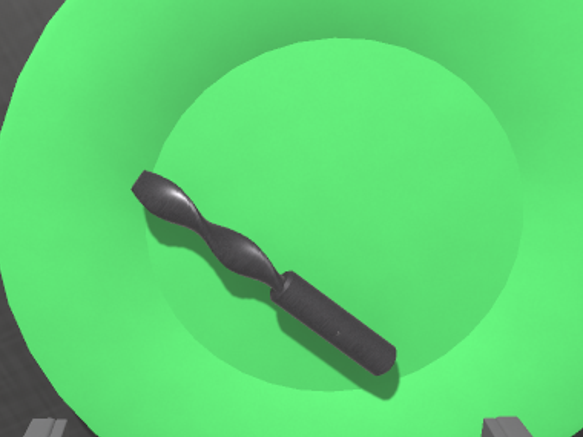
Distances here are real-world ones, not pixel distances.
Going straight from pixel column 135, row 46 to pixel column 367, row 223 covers 8.2 cm.
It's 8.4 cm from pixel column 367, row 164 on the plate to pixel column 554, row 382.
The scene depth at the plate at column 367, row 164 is 18.6 cm.
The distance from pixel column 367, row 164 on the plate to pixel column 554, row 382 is 8.4 cm.
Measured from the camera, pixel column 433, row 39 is 17.4 cm away.
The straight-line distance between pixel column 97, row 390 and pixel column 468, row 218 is 11.8 cm.
